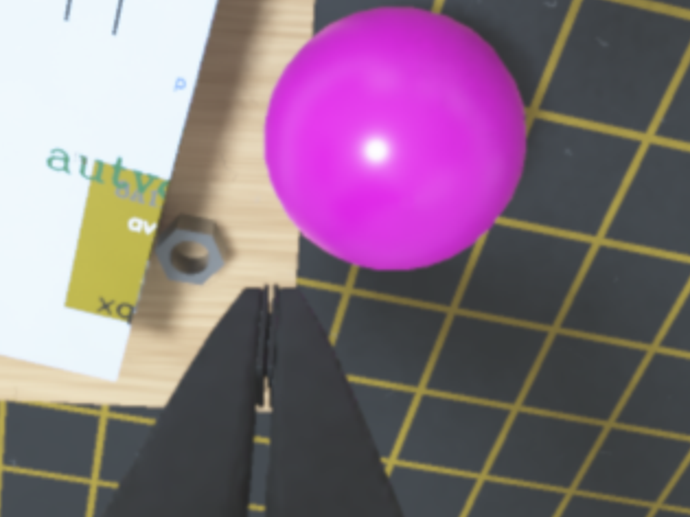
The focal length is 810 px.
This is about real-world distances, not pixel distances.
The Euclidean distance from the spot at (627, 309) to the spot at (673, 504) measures 10.5 centimeters.
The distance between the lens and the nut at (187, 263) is 26 centimeters.
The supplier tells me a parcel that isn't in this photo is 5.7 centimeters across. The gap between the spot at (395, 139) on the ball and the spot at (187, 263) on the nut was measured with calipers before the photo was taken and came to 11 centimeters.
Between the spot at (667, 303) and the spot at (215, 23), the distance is 18.1 centimeters.
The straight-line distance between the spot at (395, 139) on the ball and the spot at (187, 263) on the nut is 11 centimeters.
